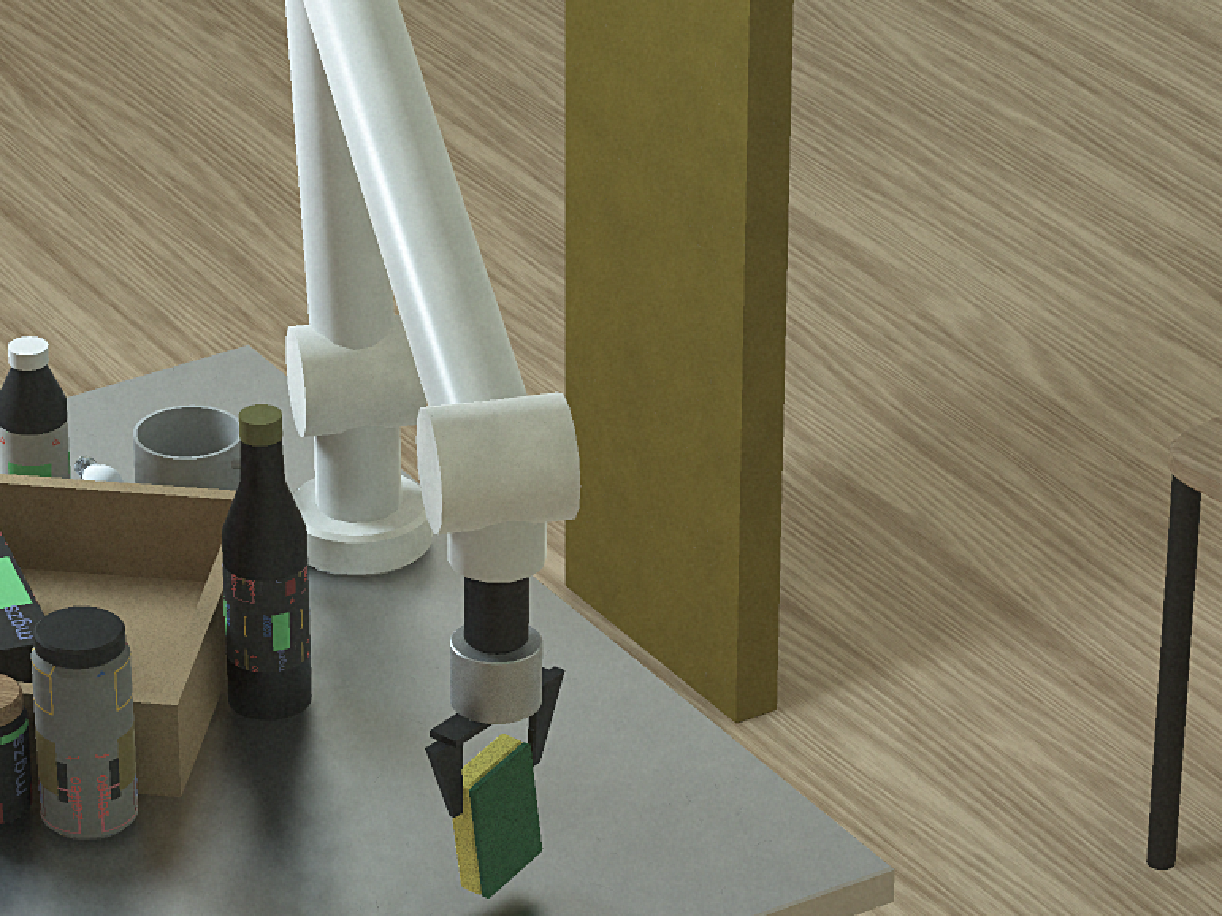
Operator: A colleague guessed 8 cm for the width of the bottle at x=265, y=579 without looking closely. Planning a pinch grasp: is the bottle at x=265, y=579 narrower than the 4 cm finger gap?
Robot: No
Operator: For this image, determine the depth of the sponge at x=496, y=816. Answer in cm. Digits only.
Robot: 353
